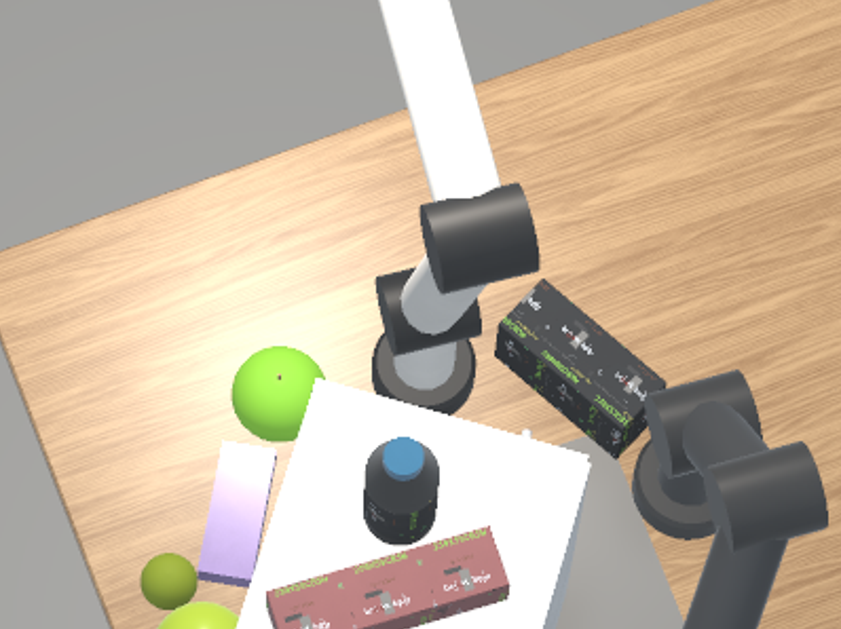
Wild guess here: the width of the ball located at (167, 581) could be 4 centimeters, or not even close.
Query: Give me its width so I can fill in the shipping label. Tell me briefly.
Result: 5 centimeters
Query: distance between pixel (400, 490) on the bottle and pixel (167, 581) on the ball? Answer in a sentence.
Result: My estimate is 43 centimeters.
